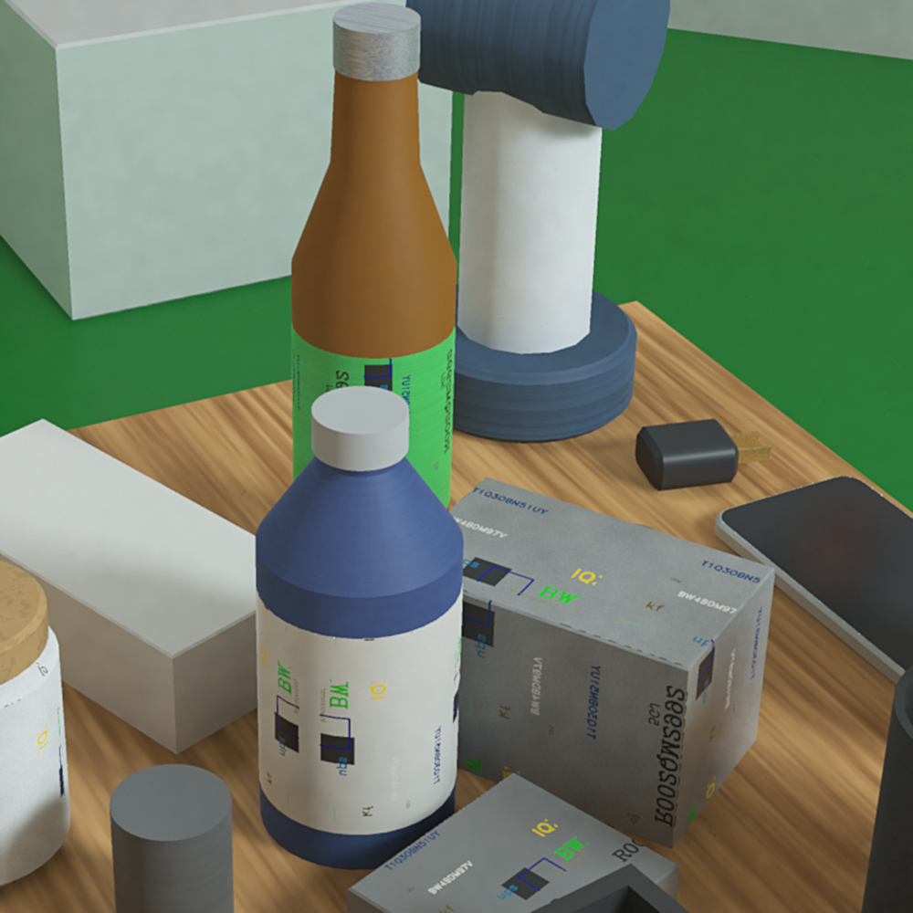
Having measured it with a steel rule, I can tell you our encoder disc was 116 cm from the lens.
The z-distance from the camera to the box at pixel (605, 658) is 76 cm.
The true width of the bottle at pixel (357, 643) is 6 cm.
